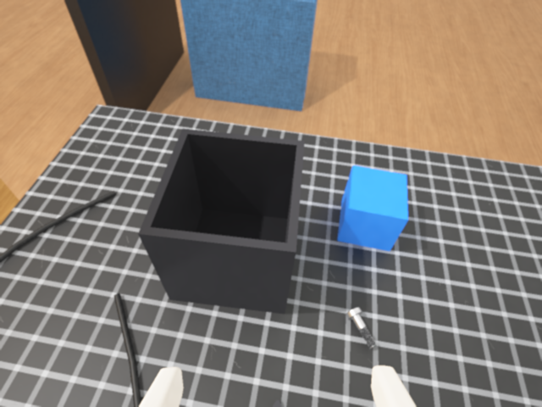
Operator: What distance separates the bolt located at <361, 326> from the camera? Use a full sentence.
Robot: The z-distance from the camera to the bolt located at <361, 326> is 24.5 cm.
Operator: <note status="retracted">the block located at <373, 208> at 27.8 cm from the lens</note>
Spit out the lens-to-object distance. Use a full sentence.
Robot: The depth of the block located at <373, 208> is 26.2 cm.
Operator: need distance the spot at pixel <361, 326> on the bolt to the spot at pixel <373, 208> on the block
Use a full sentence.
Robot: The 3D distance between the spot at pixel <361, 326> on the bolt and the spot at pixel <373, 208> on the block comes to 8.6 cm.
